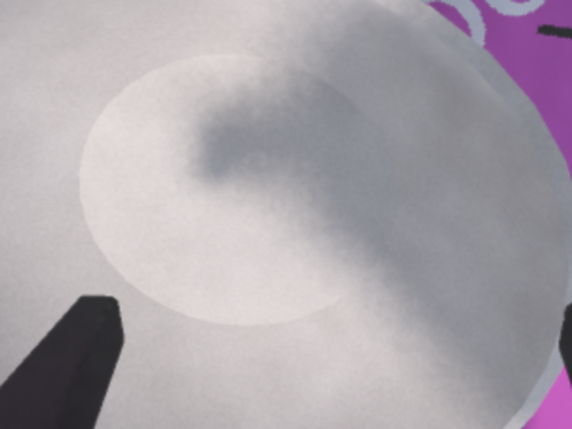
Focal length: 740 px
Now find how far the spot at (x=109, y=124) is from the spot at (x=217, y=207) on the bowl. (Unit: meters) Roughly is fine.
About 0.03 metres, straight-line.
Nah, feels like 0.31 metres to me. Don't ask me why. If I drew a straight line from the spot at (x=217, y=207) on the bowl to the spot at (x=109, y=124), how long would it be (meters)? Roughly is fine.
About 0.03 metres apart.
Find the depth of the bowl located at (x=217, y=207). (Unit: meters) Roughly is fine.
About 0.16 metres from the camera.
